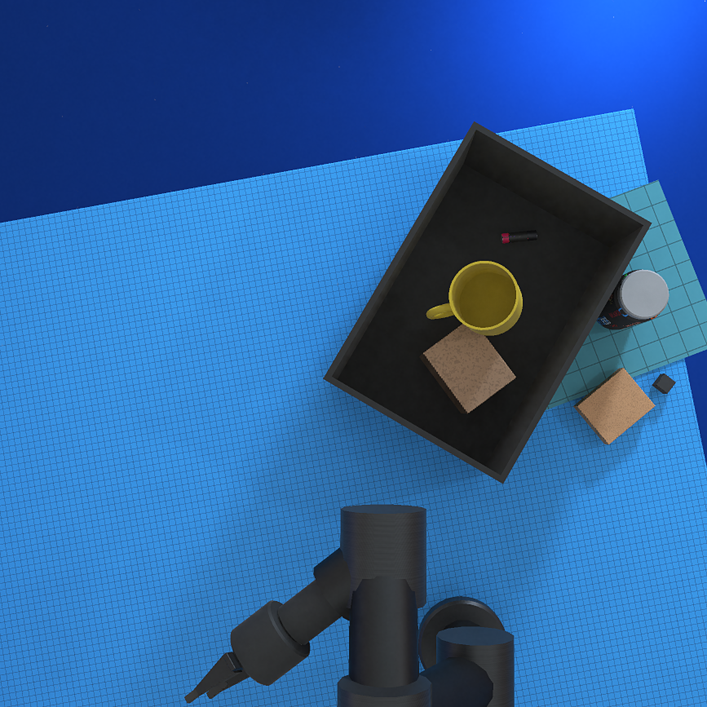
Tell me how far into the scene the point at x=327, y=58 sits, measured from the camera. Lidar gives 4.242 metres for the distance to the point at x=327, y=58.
4.242 metres

